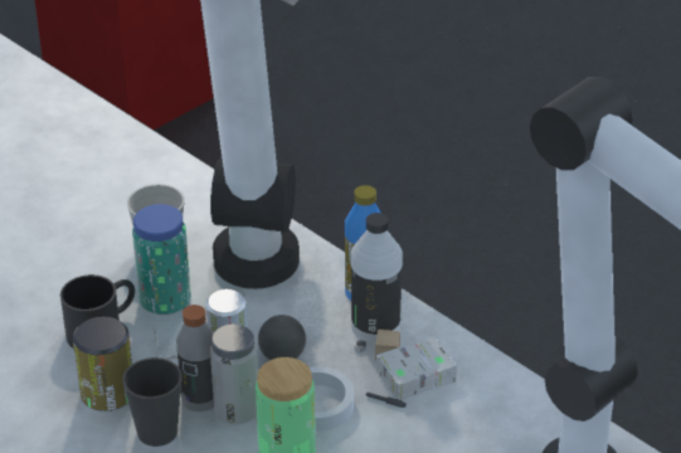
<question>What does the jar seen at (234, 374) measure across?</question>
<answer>0.06 m.</answer>
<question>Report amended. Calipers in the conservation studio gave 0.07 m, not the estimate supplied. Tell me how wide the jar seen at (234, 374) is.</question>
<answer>0.07 m.</answer>
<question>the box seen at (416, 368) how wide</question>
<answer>0.11 m.</answer>
